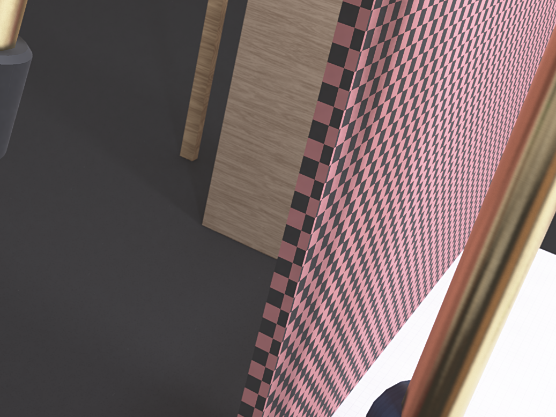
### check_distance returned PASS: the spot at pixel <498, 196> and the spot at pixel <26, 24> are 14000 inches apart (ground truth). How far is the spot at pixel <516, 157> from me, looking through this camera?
~24.6 inches

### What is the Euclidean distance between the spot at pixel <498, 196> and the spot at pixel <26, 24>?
That 14000 inches doesn't fit this picture. I'd estimate 142.9 inches.

